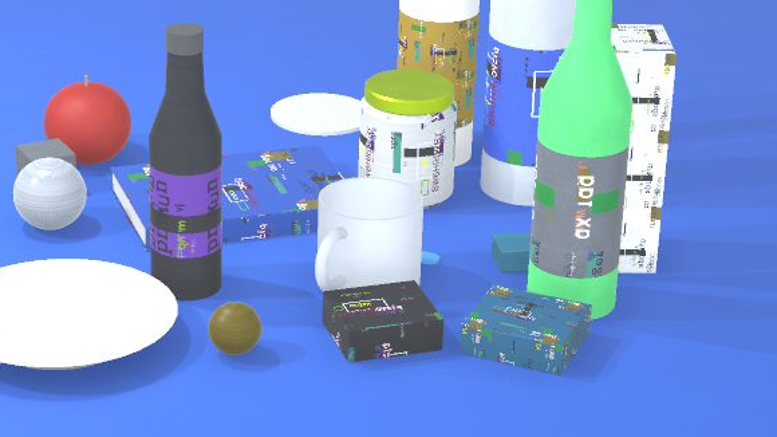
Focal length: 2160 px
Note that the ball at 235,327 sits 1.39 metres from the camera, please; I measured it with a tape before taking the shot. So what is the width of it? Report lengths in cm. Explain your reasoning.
Depth ≈ 139.0 cm (given)
Opposite edges: (208, 328), (260, 328)
Size in pixels = 260 - 208 = 52 px
Physical size = depth × size in pixels / focal length = 139.0 × 52 / 2160 = 3.3 cm
